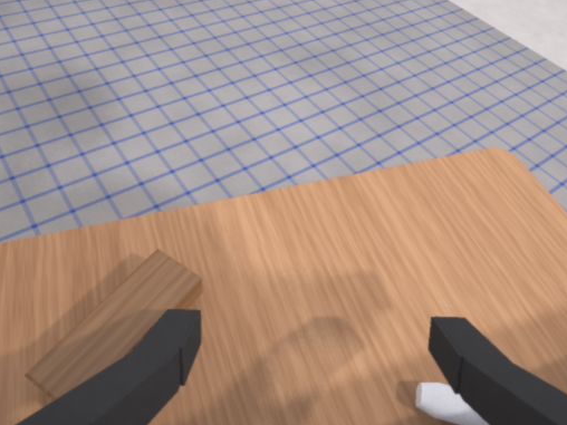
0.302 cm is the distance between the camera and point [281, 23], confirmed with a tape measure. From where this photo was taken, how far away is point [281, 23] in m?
I think there's been a mix-up: it looks like 0.302 m, not 0.302 cm.
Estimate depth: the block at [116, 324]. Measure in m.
0.143 m
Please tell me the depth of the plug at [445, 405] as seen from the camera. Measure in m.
0.144 m
